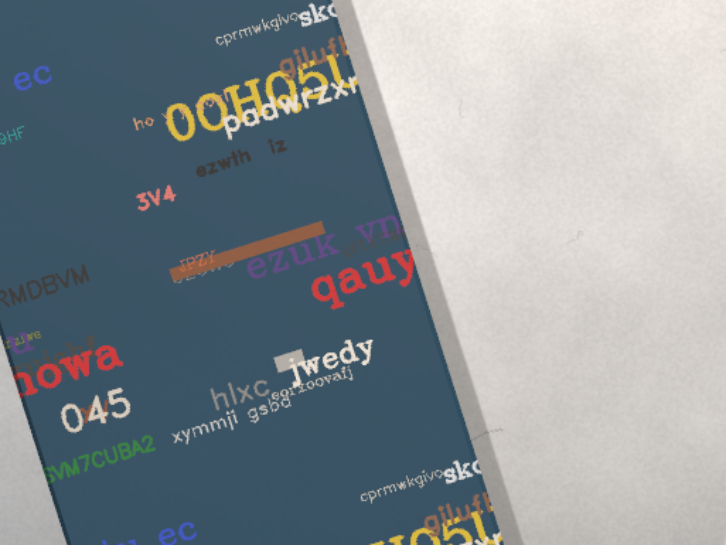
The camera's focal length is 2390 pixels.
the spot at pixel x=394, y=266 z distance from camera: 39 centimeters
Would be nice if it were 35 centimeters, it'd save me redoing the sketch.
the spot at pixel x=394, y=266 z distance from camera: 39 centimeters
